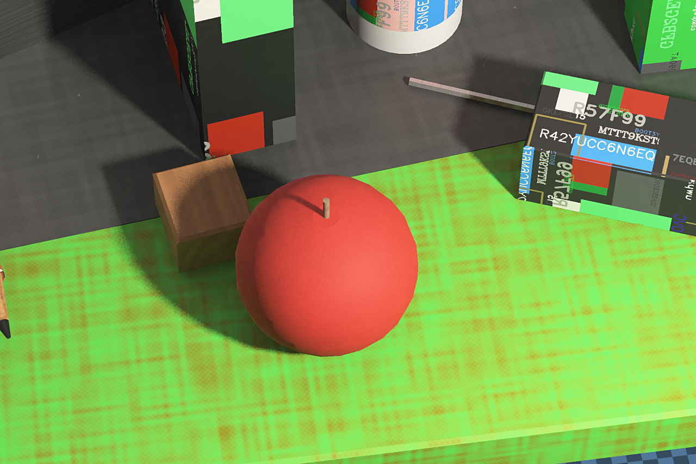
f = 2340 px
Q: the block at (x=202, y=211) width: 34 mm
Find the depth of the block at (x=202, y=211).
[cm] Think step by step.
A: True size ≈ 3.4 cm (your figure)
Opposite edges: (162, 224), (247, 201)
Size in the image = sqrt((247 - 162)^2 + (224 - 201)^2) = 88 px
Depth = focal length * true size / size in the image = 2340 * 3.4 / 88 = 90.4 cm
